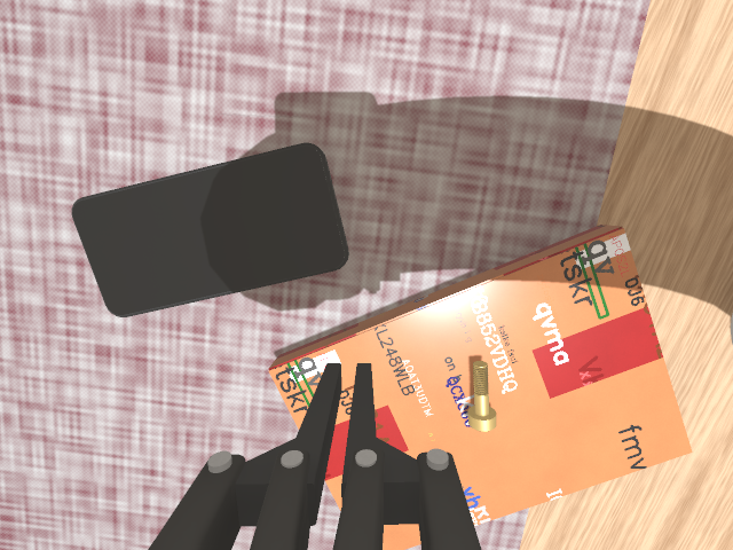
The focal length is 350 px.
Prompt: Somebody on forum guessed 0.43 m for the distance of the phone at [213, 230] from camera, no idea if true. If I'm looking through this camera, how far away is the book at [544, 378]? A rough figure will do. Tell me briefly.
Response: About 0.19 m from the camera.

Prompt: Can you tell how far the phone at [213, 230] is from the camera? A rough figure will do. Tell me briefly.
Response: I'd say 0.2 m.

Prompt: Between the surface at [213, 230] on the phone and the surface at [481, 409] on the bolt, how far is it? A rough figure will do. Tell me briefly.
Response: Around 0.18 m, point to point.

